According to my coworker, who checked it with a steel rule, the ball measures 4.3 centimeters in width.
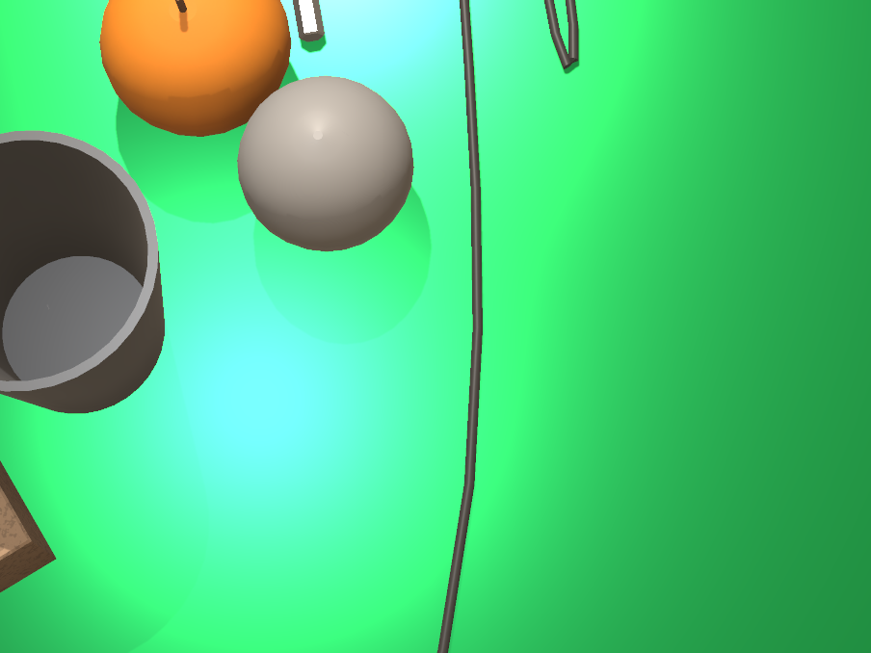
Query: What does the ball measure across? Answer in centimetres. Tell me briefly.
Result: From what you told me, 4.3 centimeters.
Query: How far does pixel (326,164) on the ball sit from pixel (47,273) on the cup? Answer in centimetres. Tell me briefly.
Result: Straight line: 8.5 centimeters.
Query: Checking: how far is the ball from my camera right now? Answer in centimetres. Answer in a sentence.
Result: The camera is 53.8 centimeters from the ball.
